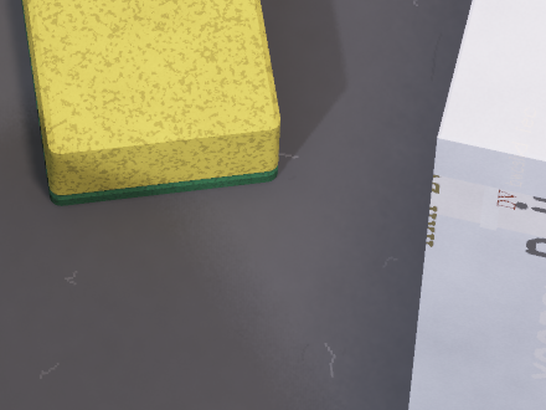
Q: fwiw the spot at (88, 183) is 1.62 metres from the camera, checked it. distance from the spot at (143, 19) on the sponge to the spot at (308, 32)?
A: 0.07 metres
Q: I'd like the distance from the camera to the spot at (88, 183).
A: 1.62 metres
